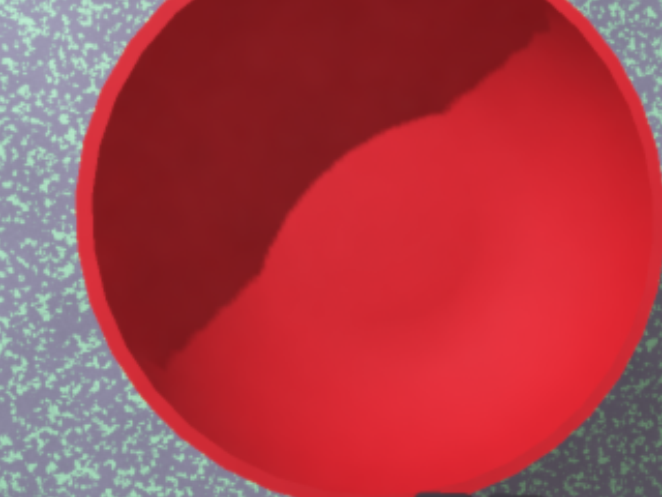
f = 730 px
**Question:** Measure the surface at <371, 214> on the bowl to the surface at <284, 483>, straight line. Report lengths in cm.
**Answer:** 6.8

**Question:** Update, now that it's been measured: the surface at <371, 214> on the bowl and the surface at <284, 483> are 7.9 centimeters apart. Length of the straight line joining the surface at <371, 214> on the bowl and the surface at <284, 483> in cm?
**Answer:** 7.9

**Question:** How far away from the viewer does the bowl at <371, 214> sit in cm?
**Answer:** 21.5

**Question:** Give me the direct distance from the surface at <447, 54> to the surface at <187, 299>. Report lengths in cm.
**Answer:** 9.6

